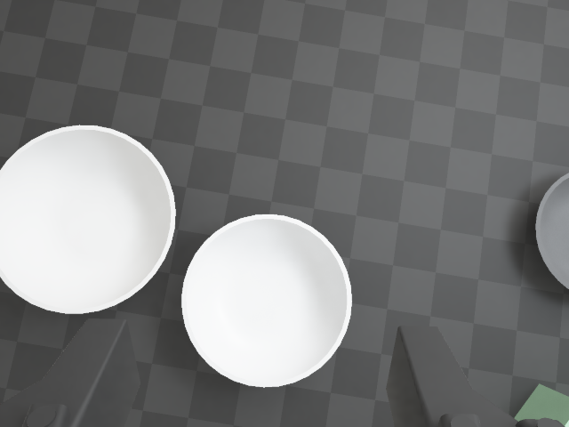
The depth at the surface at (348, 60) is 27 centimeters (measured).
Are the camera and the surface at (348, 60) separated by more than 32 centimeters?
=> Nope.
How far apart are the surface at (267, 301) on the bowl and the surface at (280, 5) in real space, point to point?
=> 18.2 centimeters.
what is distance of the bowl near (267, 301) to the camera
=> 24.8 centimeters.
